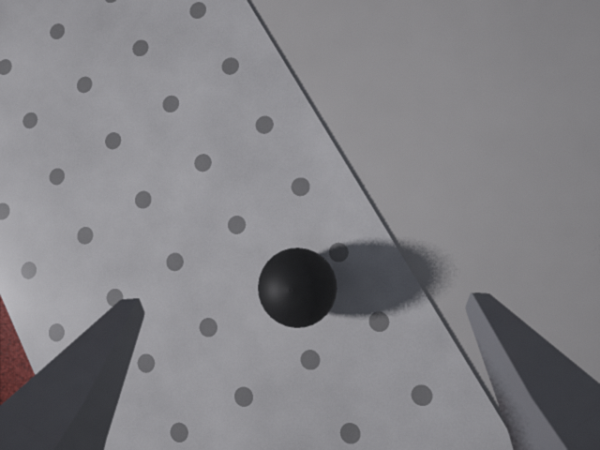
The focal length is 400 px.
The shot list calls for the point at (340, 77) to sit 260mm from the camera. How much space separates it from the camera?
Depth: 229mm.
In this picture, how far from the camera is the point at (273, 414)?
Its depth is about 216mm.
